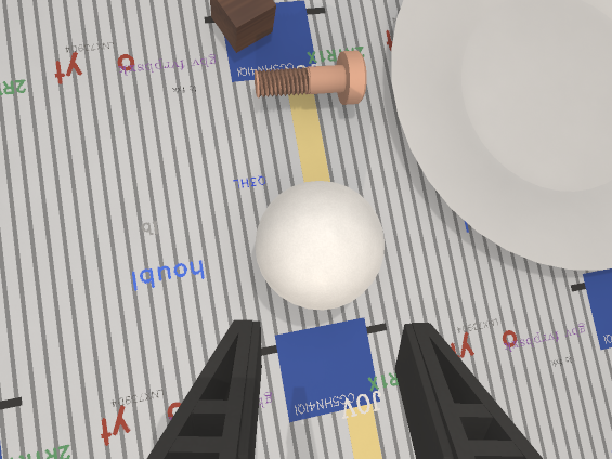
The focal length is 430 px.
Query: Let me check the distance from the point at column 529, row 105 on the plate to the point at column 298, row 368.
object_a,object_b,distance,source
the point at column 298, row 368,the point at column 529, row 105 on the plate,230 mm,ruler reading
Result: 230 mm.
